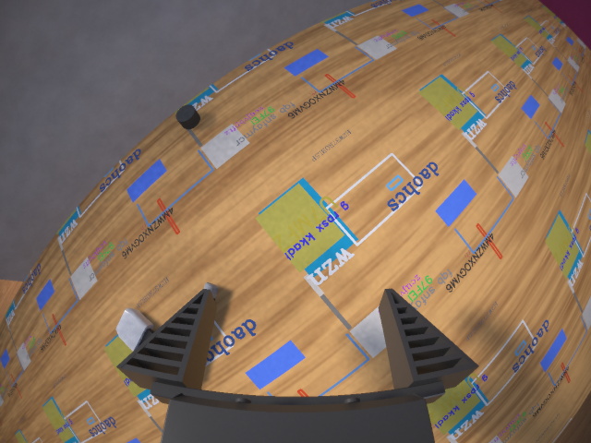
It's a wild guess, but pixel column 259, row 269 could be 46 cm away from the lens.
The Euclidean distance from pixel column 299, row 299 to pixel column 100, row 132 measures 58.6 cm.
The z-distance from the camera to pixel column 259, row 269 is 17.8 cm.
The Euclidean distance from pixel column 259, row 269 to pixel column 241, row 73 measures 17.8 cm.
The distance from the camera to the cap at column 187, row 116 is 19.6 cm.
